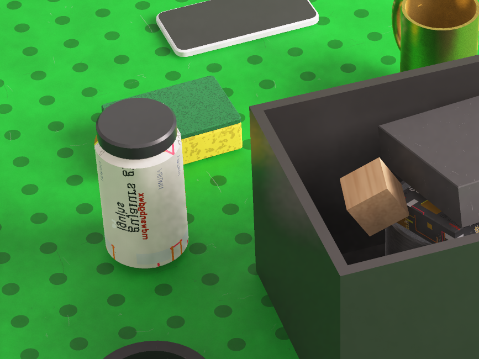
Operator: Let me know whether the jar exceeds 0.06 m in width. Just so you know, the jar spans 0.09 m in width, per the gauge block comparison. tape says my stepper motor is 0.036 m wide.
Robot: yes
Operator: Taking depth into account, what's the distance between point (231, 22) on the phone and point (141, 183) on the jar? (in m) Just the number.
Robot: 0.47
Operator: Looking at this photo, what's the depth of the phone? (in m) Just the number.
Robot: 2.41
